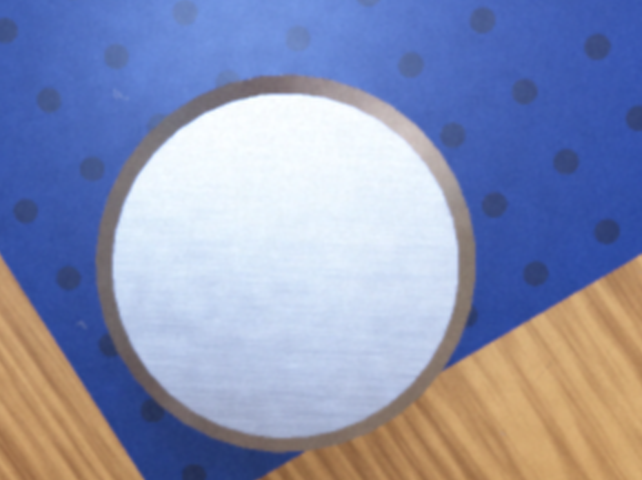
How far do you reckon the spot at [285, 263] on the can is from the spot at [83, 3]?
0.139 m

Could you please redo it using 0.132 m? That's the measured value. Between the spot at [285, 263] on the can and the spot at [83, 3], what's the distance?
0.132 m

